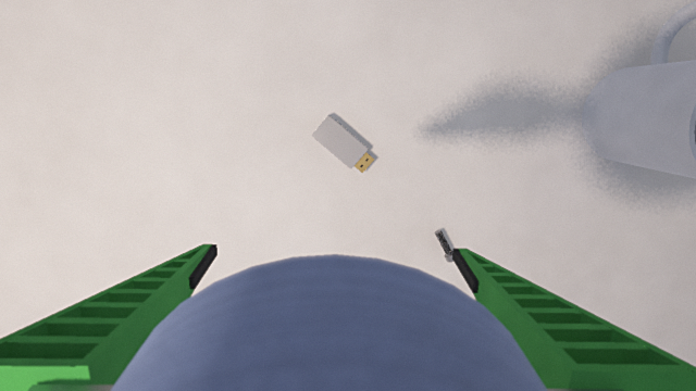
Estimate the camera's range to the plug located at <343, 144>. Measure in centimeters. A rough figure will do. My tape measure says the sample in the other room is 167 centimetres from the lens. 32
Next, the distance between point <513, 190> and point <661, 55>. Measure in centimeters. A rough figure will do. 13
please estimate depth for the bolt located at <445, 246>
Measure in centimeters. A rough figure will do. 34
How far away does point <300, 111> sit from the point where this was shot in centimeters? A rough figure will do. 32
